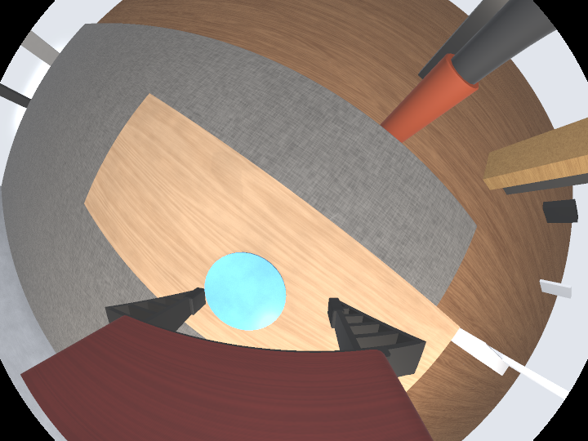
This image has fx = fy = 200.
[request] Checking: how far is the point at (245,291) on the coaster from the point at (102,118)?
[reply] about 37.9 centimetres
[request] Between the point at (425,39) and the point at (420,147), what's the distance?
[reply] about 124.8 centimetres
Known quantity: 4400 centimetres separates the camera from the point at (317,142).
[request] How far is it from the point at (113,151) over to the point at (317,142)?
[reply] about 29.6 centimetres
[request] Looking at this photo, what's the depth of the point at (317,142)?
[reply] 4400 centimetres can't be right. It looks like about 21.5 centimetres.
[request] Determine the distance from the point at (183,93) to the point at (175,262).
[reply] about 22.4 centimetres
